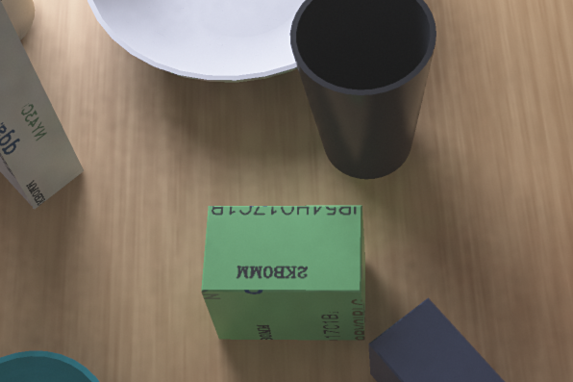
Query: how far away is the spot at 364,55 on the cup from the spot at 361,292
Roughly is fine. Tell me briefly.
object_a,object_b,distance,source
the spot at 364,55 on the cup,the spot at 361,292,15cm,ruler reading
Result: 15cm
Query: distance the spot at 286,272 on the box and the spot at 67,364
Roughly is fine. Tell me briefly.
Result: I get 13cm.
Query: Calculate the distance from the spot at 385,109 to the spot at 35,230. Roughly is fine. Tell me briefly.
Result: 22cm
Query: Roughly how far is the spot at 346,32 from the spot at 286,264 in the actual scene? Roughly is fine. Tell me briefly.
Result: Straight line: 14cm.
